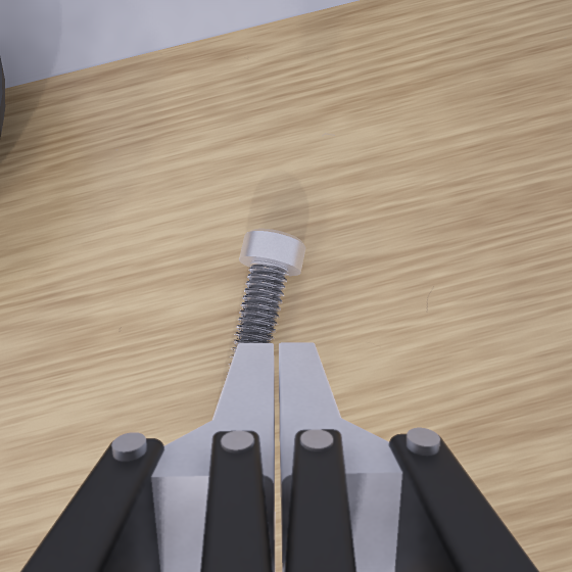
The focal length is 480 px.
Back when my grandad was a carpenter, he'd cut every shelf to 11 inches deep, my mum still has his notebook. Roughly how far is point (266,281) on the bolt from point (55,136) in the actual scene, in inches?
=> 6.1 inches
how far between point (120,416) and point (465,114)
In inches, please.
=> 9.5 inches
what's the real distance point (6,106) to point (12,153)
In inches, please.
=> 1.2 inches
